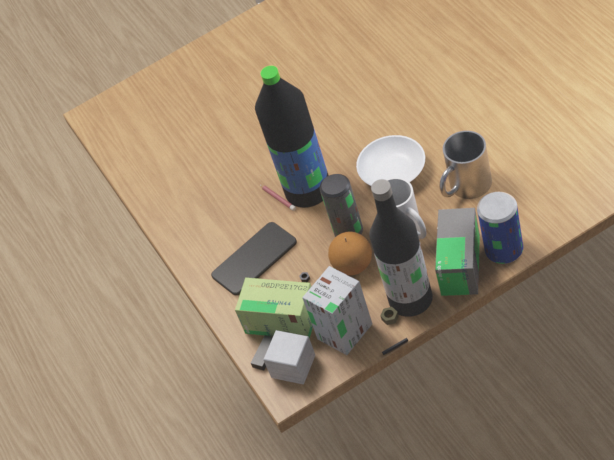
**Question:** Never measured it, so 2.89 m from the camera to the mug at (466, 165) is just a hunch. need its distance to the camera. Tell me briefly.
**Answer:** The scene depth at the mug at (466, 165) is 2.43 m.

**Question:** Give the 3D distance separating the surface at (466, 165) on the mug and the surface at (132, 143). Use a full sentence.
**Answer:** As the crow flies, the surface at (466, 165) on the mug to the surface at (132, 143) is 0.7 m.

